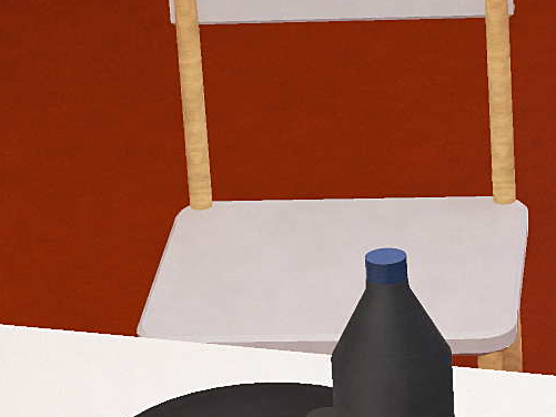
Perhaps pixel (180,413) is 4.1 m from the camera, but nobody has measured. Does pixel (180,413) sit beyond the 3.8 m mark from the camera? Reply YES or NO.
NO
